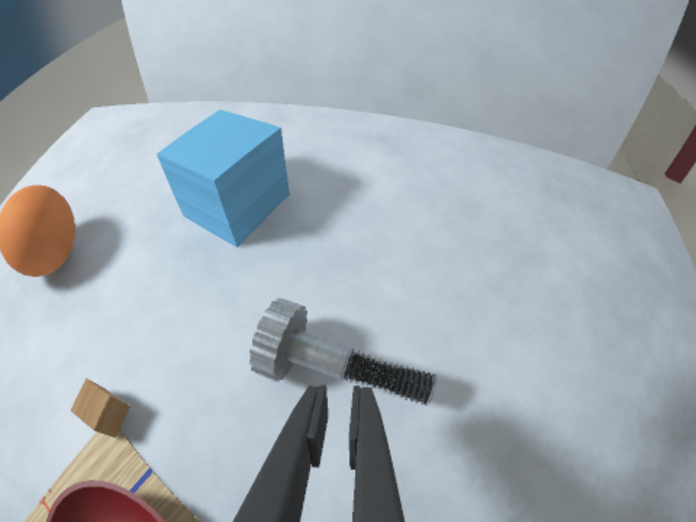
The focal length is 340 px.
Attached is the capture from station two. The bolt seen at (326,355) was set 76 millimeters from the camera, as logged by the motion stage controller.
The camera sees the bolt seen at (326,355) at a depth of 76 millimeters.
